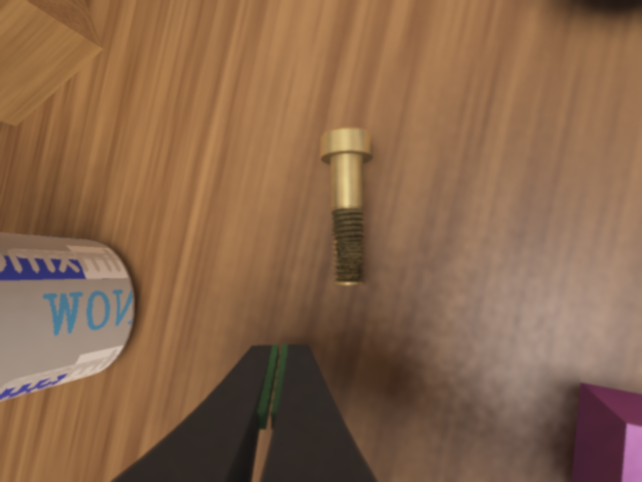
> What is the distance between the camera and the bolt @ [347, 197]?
106mm
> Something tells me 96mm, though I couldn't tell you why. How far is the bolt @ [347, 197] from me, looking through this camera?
106mm
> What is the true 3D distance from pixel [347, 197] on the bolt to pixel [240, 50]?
75mm
